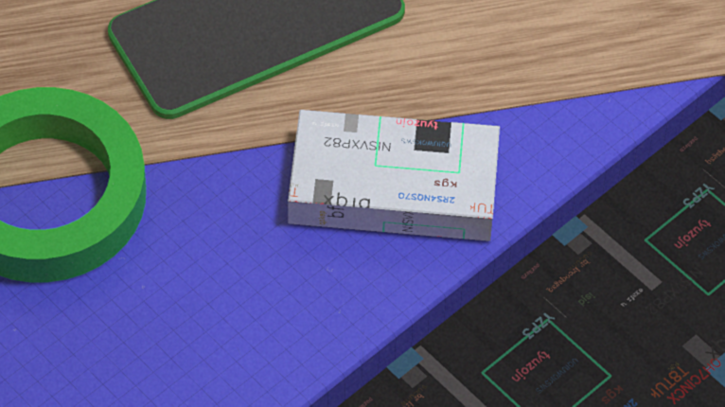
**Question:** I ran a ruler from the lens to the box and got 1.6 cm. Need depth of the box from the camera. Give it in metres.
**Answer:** I think there's been a mix-up: it looks like 1.62 metres, not 1.6 cm.

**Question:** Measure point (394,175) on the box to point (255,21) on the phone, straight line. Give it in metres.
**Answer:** Around 0.14 metres, point to point.

